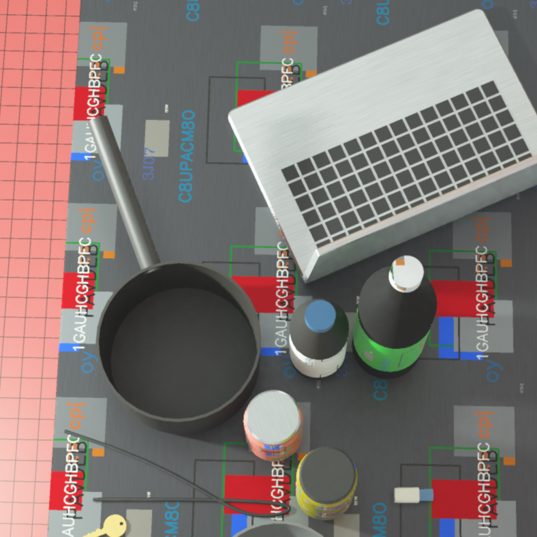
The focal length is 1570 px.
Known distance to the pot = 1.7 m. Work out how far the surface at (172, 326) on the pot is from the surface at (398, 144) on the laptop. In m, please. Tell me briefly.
It comes to 0.32 m.
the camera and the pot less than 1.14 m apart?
nope
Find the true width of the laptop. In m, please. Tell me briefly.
0.32 m wide.
